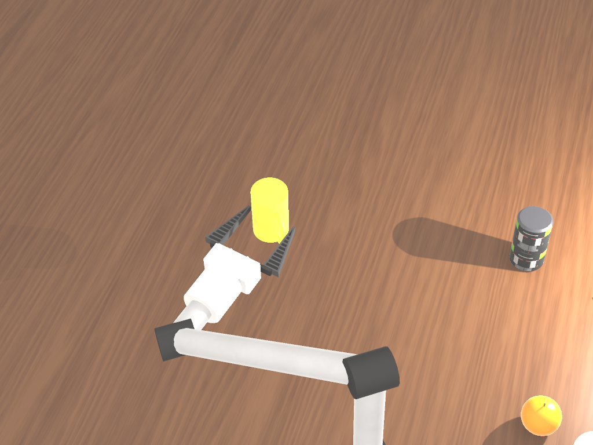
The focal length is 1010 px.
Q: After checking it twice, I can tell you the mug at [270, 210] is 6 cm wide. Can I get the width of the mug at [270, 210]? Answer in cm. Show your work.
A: Physical size = 6.0 cm (given)
No estimate is needed, so the answer is 6.0 cm.
